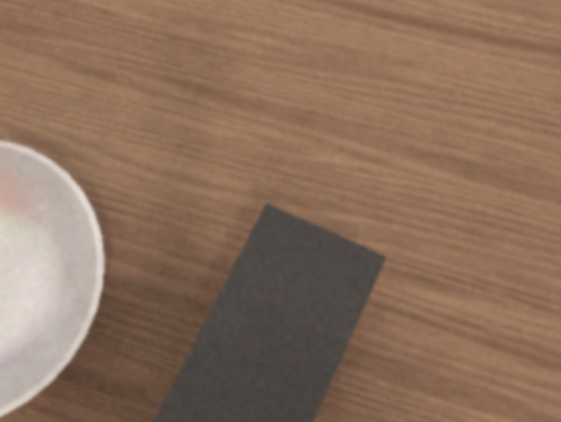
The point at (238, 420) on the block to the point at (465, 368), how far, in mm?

133mm

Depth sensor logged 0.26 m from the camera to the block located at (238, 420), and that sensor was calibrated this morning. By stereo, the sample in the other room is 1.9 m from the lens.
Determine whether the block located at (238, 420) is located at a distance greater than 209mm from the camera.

Yes

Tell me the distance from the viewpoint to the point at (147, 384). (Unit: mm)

331mm

